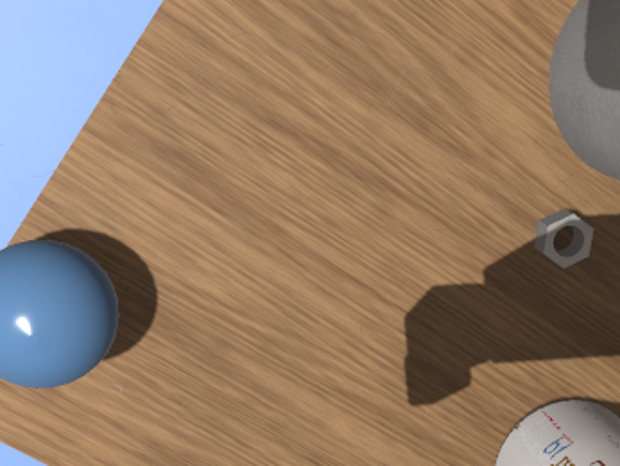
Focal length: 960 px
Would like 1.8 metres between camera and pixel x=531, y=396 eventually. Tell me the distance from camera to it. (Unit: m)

The distance between the lens and pixel x=531, y=396 is 0.332 metres.

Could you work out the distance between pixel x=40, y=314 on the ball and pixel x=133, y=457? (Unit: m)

Measured point to point, pixel x=40, y=314 on the ball and pixel x=133, y=457 are 0.08 metres apart.

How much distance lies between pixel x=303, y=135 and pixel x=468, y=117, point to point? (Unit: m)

From pixel x=303, y=135 to pixel x=468, y=117 it is 0.053 metres.

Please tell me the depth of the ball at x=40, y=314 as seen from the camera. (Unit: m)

The range from the camera to the ball at x=40, y=314 is 0.257 metres.

